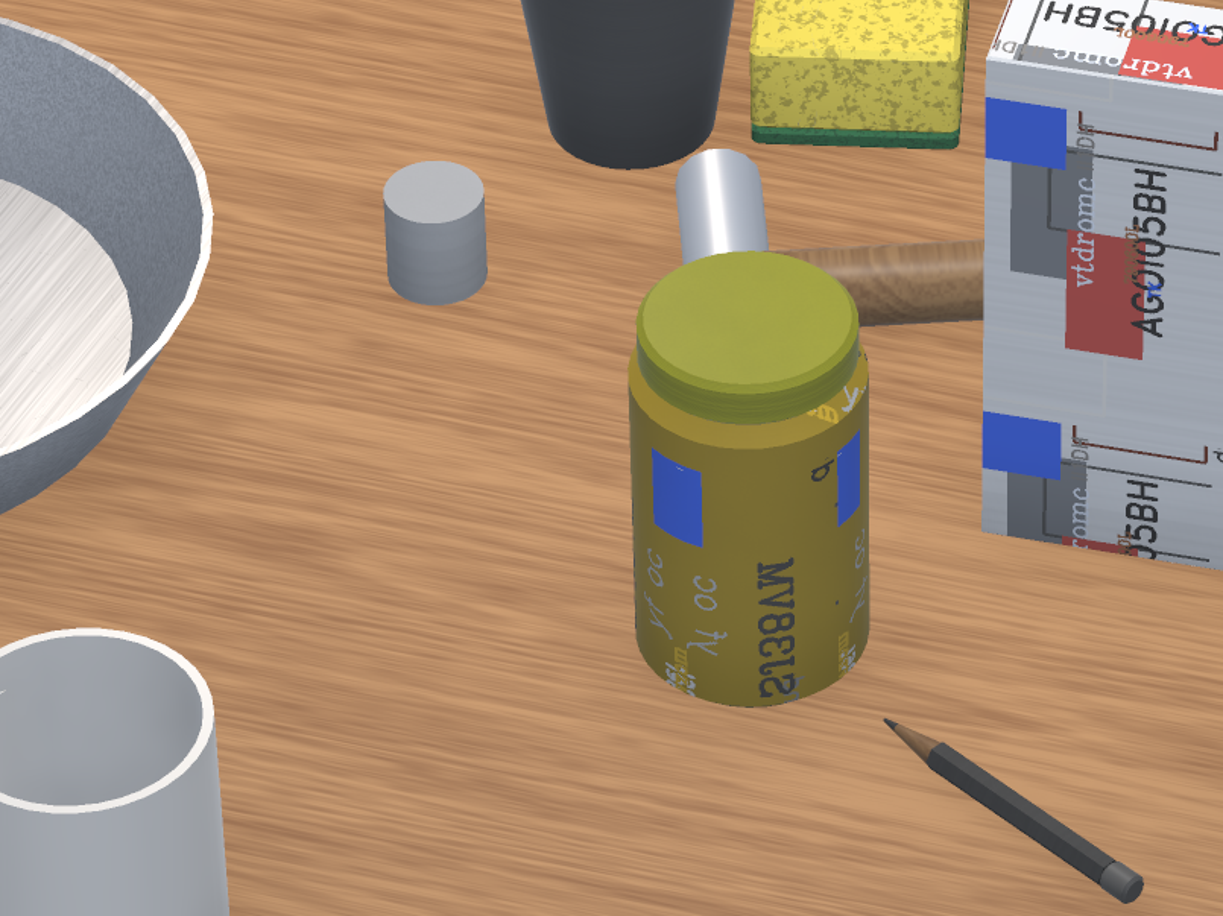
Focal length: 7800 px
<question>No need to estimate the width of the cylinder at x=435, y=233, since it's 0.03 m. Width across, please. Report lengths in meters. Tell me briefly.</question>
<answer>0.03 m wide.</answer>
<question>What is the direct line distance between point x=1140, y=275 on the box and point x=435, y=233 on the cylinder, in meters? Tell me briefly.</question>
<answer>0.25 m</answer>
